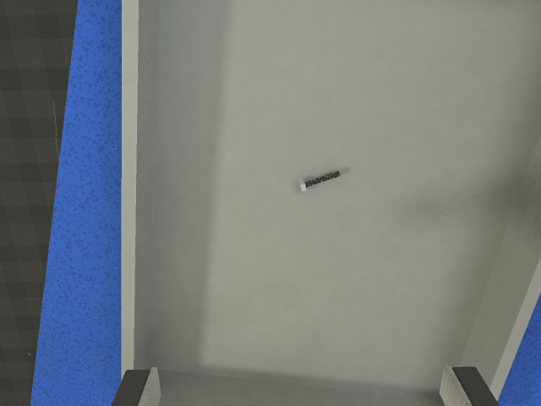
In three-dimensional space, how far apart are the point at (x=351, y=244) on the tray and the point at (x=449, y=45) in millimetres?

114 mm

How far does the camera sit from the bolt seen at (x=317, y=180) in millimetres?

226 mm

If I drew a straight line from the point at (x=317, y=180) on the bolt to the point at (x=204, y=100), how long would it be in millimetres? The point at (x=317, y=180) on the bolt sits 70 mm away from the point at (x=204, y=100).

70 mm

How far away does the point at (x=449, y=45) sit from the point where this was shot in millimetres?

201 mm

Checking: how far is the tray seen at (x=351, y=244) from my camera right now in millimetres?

238 mm

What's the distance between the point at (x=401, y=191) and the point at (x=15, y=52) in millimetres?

208 mm

